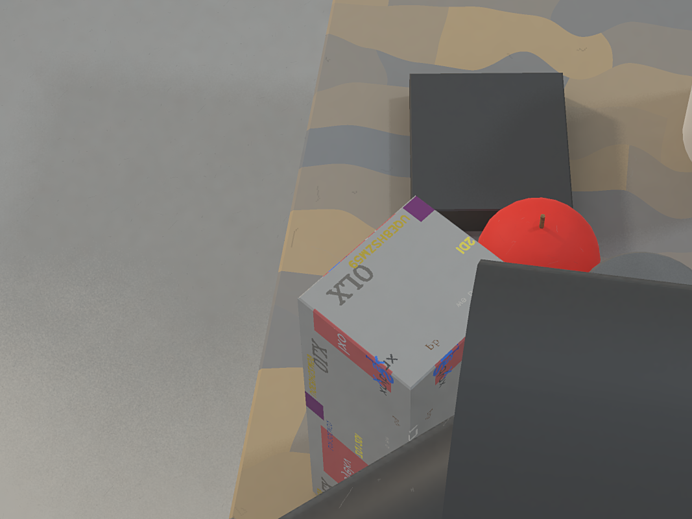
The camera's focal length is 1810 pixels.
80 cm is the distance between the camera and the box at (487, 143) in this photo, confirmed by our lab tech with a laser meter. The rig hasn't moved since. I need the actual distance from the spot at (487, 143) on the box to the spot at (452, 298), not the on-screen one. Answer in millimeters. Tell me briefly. 209 mm
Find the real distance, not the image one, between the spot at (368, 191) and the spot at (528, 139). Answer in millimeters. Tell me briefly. It comes to 75 mm.
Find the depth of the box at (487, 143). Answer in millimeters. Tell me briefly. Based on your figure, 800 mm.
